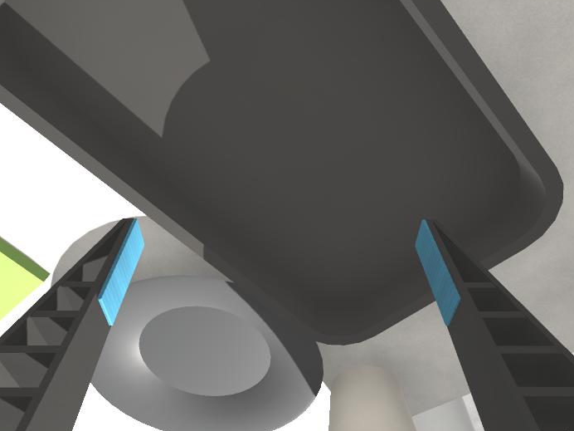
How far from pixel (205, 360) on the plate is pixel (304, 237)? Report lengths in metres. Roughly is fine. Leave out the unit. 0.12
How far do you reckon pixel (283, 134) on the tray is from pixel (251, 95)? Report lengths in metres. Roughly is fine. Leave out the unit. 0.02
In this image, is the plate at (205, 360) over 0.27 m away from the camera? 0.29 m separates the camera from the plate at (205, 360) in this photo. Yes.
